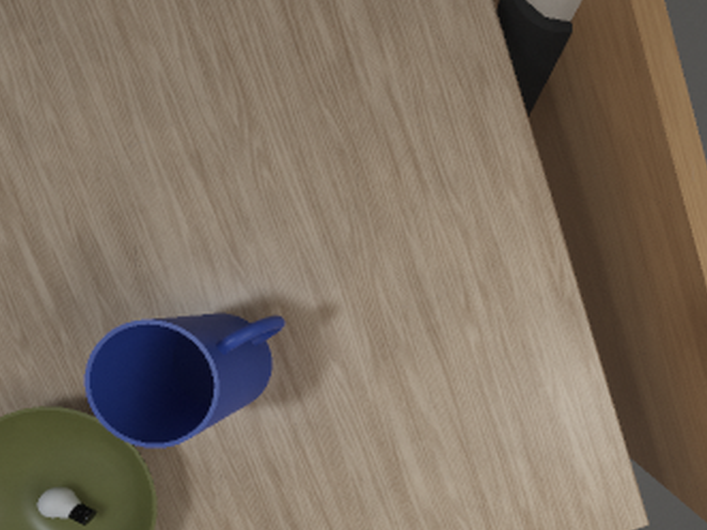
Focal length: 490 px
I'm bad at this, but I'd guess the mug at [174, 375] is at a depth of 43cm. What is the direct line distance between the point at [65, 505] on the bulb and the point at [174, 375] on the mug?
13.5cm.

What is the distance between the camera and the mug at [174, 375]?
44.8cm.

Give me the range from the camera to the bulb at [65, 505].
43.9cm.

